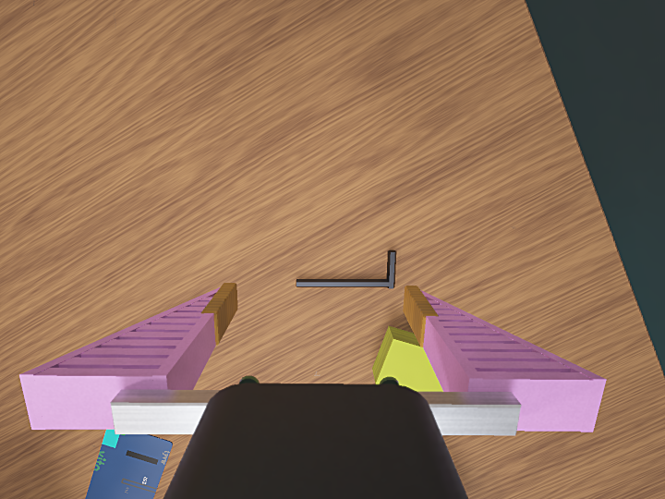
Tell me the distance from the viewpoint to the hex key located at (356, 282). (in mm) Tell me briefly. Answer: In camera coordinates, the hex key located at (356, 282) has a depth of 259 mm.
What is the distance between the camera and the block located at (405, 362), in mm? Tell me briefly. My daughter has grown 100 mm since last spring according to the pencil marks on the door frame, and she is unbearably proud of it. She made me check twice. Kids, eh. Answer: Relative to the camera, the block located at (405, 362) sits at a depth of 259 mm.
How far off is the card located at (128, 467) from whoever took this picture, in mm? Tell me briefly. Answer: Relative to the camera, the card located at (128, 467) sits at a depth of 302 mm.
